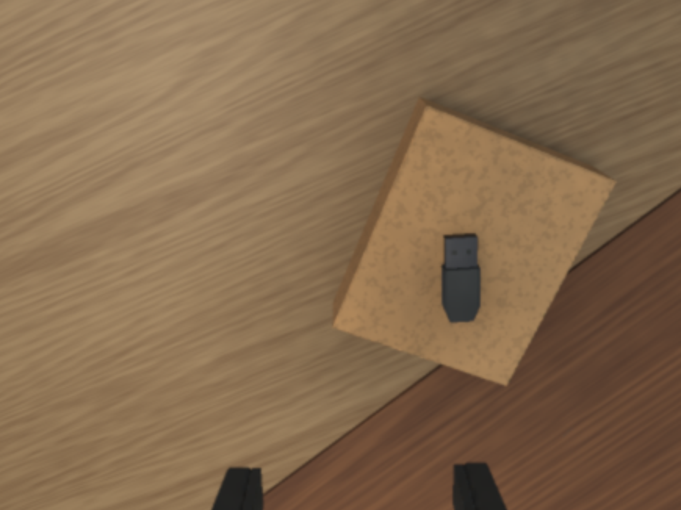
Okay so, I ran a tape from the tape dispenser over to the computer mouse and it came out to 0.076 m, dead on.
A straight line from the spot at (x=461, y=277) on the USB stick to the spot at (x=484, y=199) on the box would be 0.03 m long.
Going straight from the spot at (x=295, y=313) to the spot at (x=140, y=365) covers 0.073 m.
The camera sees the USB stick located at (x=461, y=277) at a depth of 0.236 m.
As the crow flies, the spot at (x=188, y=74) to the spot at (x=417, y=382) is 0.163 m.
